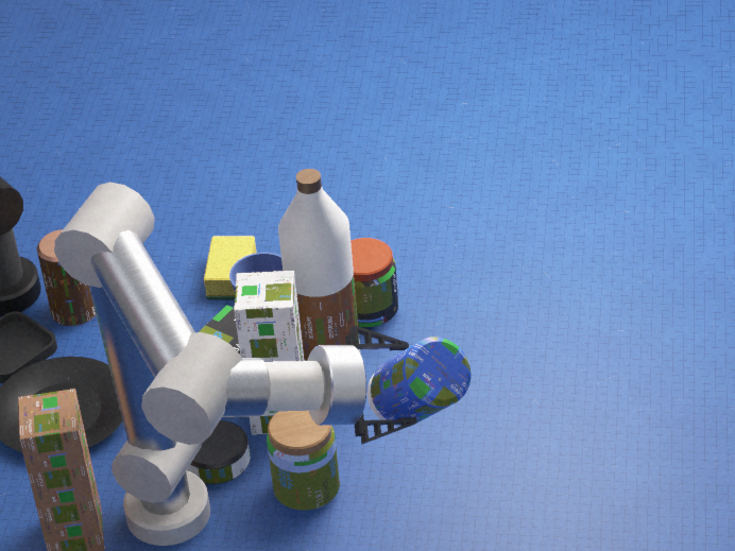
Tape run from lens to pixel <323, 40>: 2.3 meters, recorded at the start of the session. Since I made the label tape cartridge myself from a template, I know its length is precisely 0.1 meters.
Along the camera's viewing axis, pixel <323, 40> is 2.3 meters out.
